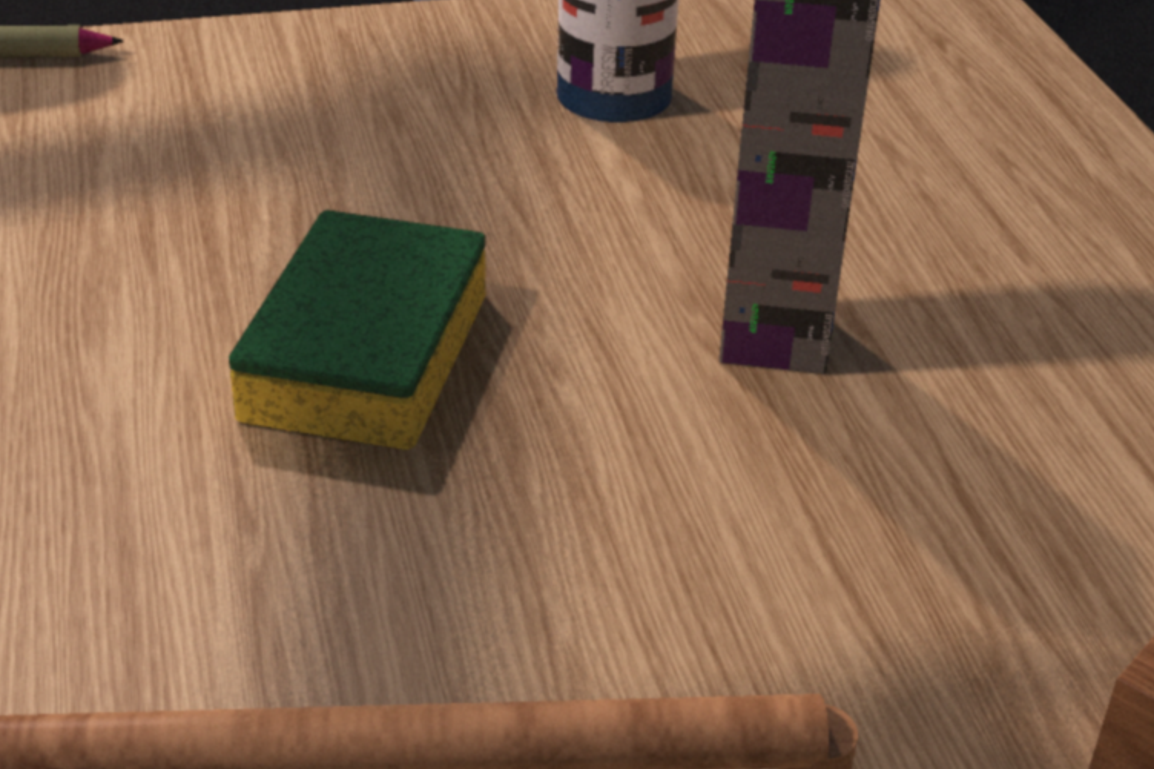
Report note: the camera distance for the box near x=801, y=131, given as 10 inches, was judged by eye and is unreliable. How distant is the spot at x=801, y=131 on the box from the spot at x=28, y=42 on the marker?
Approximately 17 inches
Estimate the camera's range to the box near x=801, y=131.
Approximately 24.8 inches
